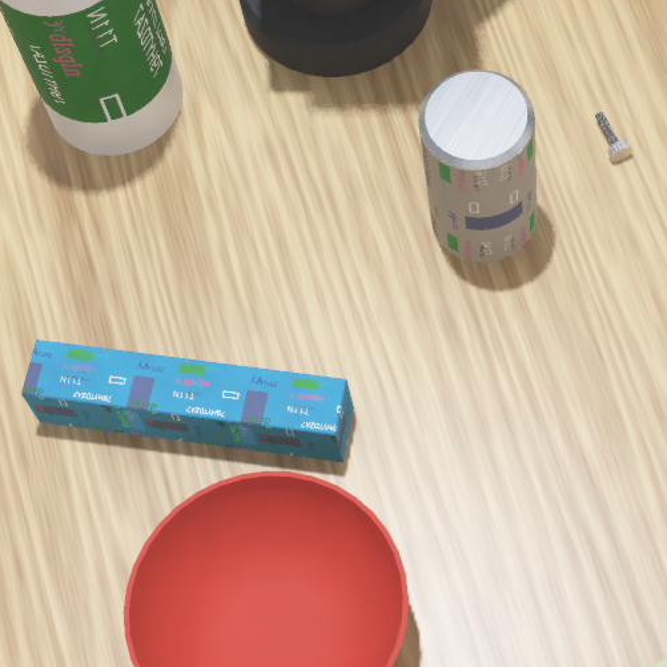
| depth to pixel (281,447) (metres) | 1.117 |
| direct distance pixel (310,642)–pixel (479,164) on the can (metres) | 0.285 |
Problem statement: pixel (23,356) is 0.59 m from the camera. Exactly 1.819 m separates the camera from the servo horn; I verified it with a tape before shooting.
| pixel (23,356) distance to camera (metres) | 0.59 |
